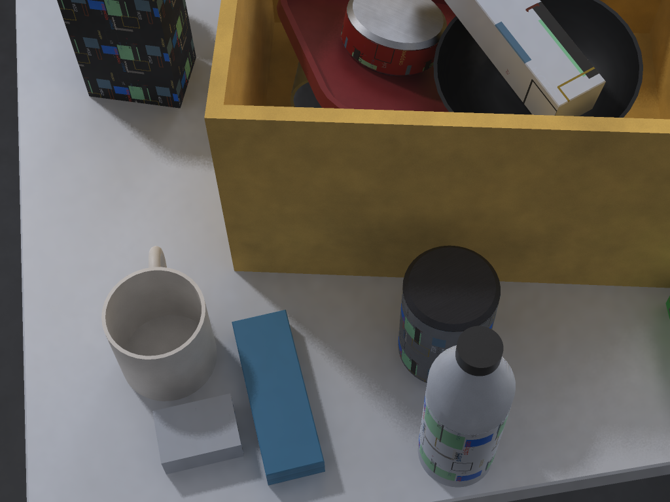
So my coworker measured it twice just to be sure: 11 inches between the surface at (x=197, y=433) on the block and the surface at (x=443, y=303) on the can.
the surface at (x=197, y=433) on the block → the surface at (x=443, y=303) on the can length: 11 inches
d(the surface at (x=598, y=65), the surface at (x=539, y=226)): 7 inches
